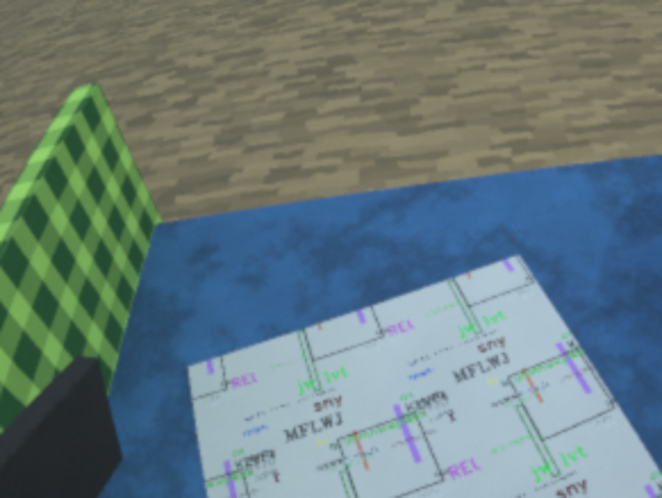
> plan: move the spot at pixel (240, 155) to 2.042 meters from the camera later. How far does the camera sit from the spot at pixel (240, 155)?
1.751 meters
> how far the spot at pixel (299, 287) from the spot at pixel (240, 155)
1.423 meters
